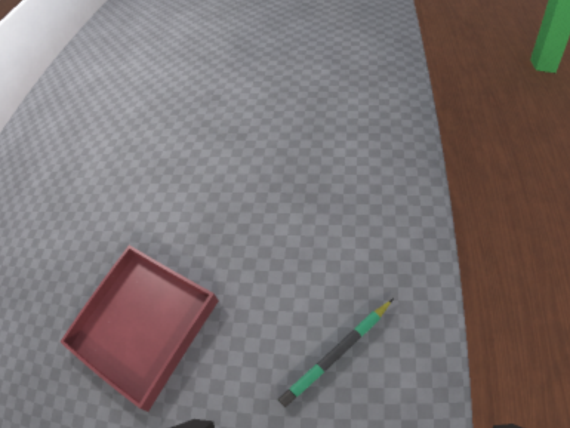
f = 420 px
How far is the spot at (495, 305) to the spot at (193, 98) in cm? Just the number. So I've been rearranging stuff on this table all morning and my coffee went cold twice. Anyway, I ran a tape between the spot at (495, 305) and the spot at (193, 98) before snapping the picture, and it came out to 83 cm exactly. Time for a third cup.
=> 83
